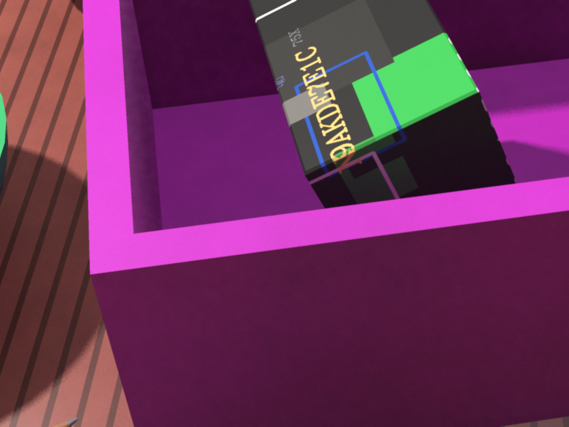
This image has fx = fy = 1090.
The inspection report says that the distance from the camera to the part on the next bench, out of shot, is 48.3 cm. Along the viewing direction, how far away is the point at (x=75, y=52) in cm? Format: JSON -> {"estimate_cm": 54.3}
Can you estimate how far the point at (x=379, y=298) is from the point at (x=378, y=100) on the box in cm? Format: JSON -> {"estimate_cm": 6.4}
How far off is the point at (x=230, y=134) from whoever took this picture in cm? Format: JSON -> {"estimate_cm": 49.7}
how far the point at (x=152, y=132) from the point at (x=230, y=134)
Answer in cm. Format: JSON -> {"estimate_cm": 3.7}
